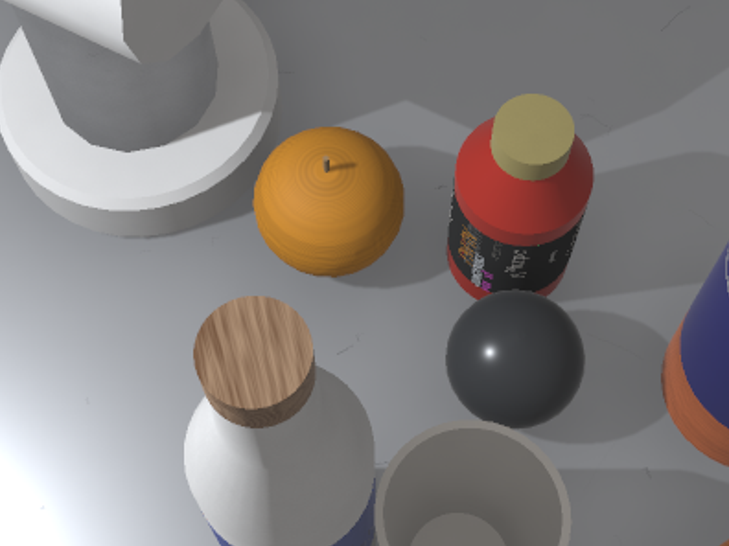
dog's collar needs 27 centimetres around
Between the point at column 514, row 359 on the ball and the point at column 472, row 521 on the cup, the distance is 7 centimetres.
